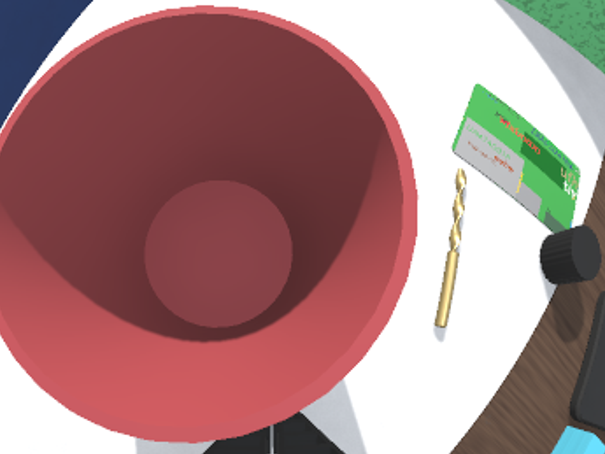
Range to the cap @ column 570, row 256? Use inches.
5 in

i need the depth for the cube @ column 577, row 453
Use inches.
4.4 in

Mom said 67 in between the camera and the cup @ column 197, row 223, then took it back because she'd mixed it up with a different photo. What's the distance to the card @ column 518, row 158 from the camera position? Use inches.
6.4 in

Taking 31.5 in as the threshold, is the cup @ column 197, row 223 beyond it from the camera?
no

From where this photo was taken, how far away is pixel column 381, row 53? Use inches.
6.6 in

